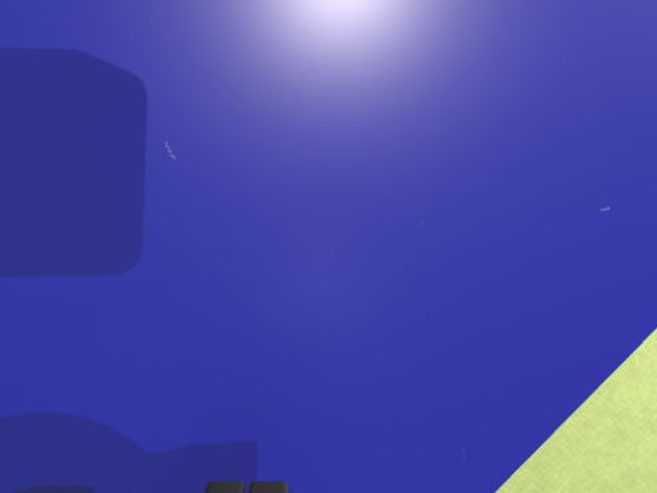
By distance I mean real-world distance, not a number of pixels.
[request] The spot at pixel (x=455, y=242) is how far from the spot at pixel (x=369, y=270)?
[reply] About 2.1 centimetres
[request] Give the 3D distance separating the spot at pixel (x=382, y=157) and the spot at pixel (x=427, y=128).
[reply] About 1.1 centimetres
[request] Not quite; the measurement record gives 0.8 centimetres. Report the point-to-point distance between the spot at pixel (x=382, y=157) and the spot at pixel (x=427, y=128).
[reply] 0.8 centimetres
